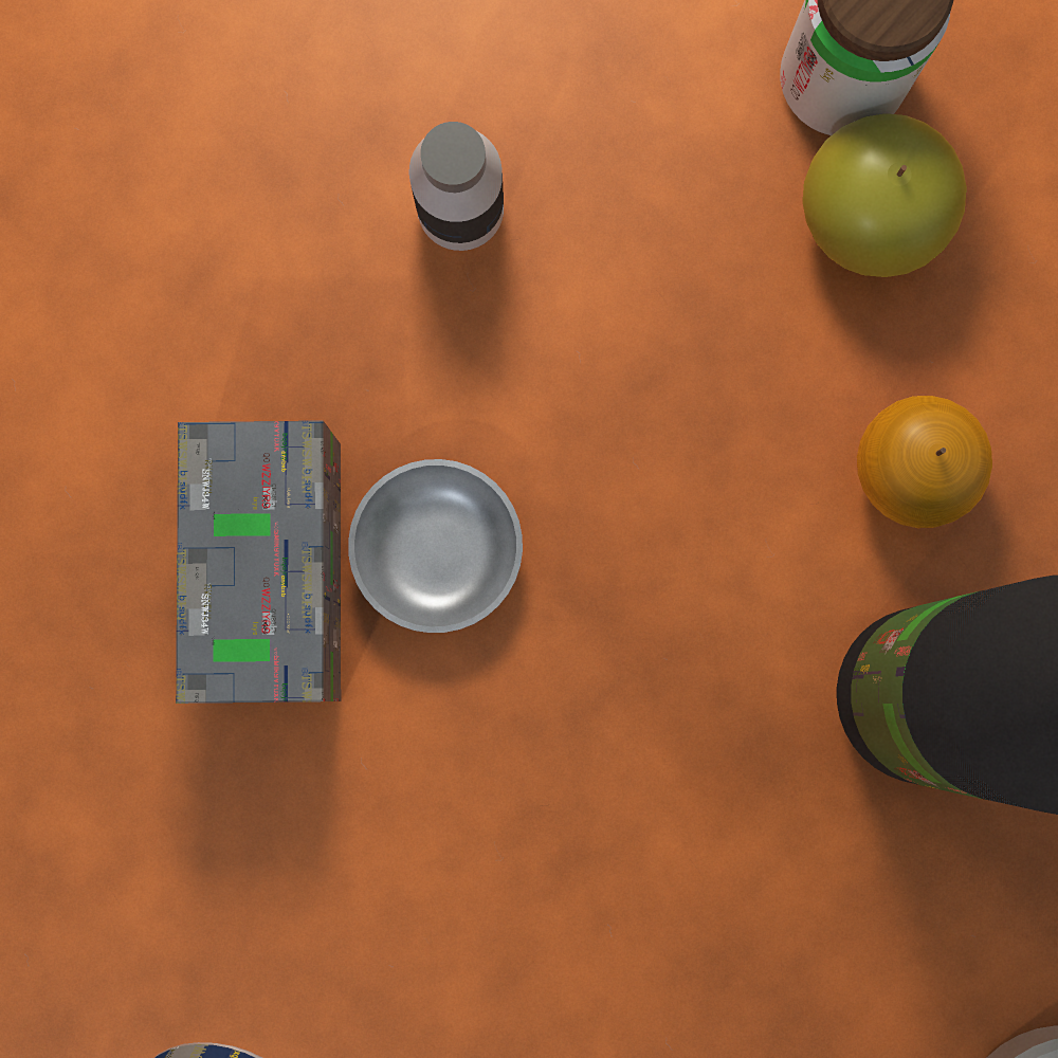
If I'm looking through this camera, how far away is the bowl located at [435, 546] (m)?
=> 0.876
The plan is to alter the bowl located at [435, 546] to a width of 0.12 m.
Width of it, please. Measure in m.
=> 0.085
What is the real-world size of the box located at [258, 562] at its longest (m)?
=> 0.129
